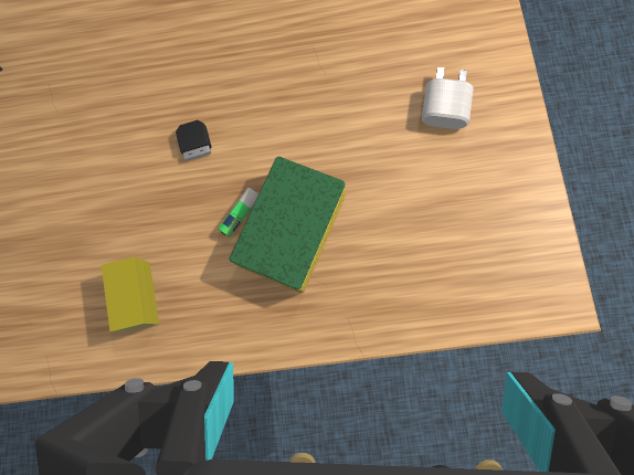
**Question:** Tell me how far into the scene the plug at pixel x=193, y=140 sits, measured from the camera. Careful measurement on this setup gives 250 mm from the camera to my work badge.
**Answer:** roughly 447 mm

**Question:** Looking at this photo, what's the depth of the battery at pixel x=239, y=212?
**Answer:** roughly 424 mm

